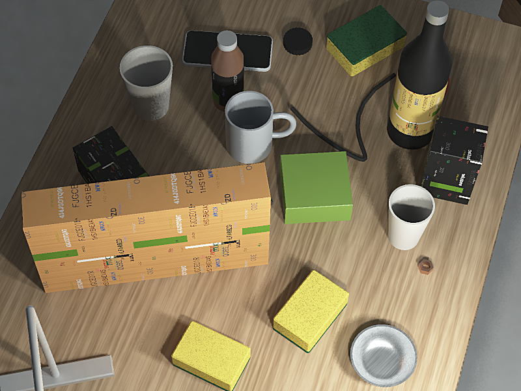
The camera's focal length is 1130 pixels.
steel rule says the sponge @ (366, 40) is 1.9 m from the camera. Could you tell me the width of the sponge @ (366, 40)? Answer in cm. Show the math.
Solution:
Distance from the camera ≈ 190.0 cm (given)
Opposite edges: (354, 19), (378, 61)
Size in the image = √((378 − 354)² + (61 − 19)²) = 48 px
True size = distance from the camera × size in the image / focal length = 190.0 × 48 / 1130 = 8.1 cm
